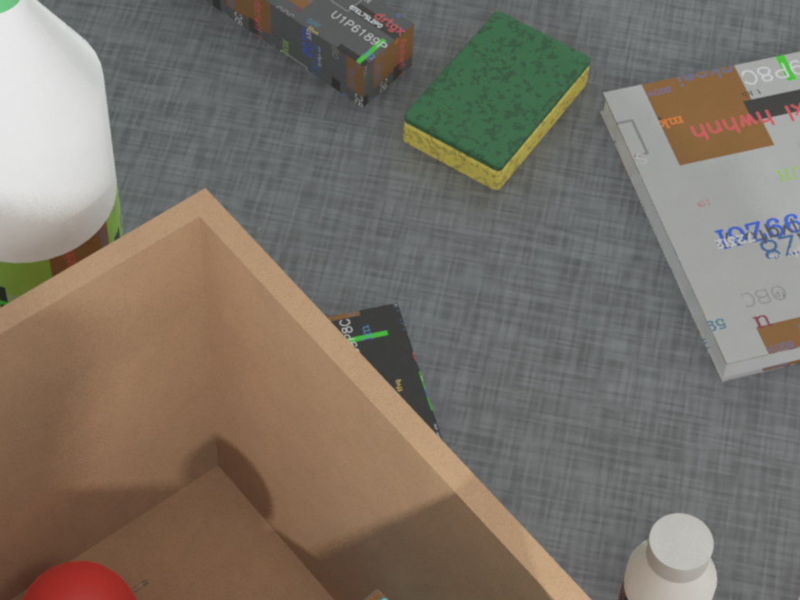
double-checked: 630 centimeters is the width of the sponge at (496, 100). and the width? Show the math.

630 centimeters can't be right, so I'll go by the picture.
Distance ≈ 125.2 cm
Endpoints: (451, 61), (542, 137)
Apparent span = √((542 − 451)² + (137 − 61)²) = 119 px
Focal length ≈ 2110 px
Real span = distance × apparent span / focal length = 125.2 × 119 / 2110 = 7.1 cm
